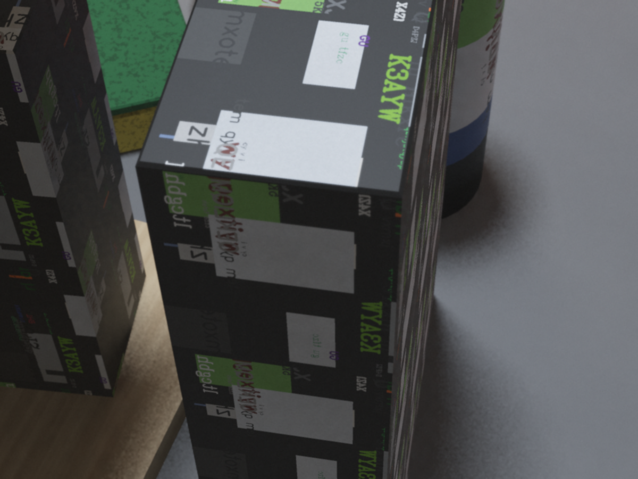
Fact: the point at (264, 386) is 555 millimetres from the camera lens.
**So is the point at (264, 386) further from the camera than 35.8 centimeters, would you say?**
Yes

